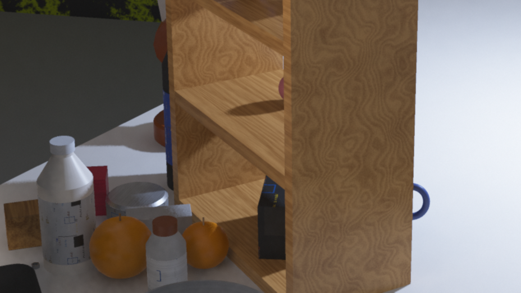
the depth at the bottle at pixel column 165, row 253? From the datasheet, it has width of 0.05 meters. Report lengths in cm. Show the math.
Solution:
True size ≈ 5.0 cm (your figure)
Endpoints: (146, 253), (185, 251)
Apparent size = sqrt((185 - 146)^2 + (253 - 251)^2) = 39 px
Focal length ≈ 1220 px
Depth = focal length * true size / apparent size = 1220 * 5.0 / 39 = 156.4 cm
